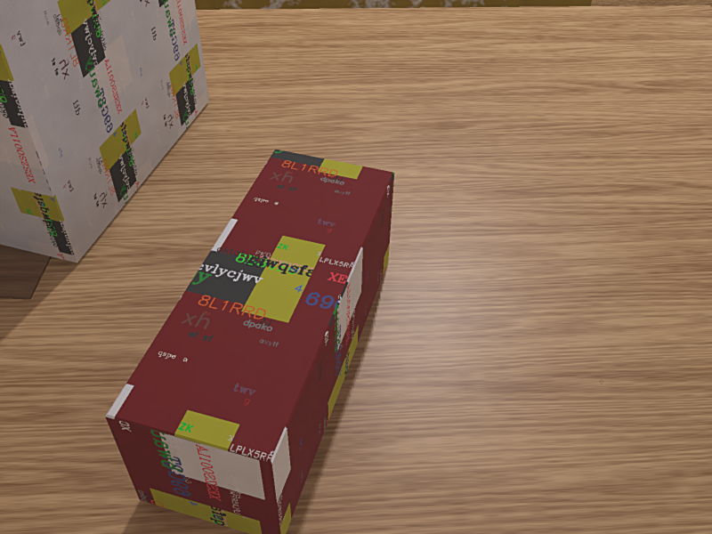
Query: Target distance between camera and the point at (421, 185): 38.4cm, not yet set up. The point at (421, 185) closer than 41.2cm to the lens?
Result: no
